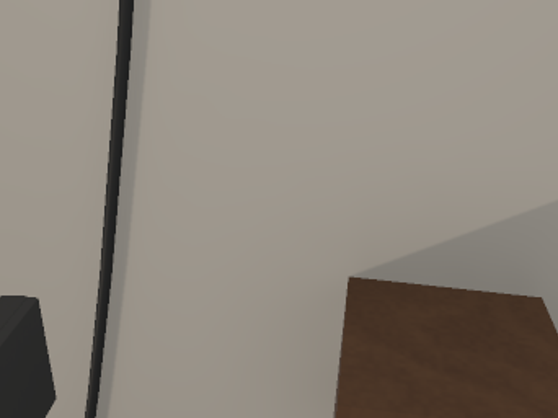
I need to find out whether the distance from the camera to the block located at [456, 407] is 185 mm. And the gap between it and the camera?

121 mm

